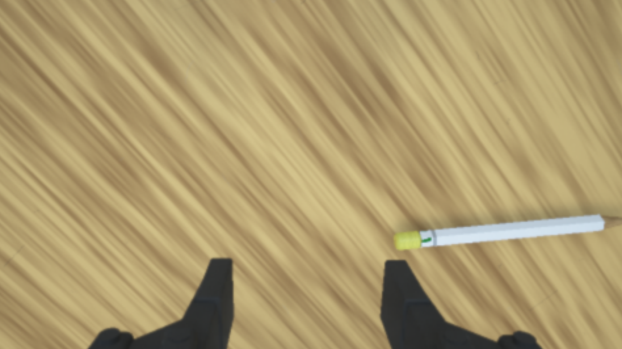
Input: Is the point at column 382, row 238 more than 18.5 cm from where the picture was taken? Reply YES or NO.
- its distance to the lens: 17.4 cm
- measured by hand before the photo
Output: NO
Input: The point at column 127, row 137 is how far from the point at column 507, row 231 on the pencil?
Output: 15.3 cm
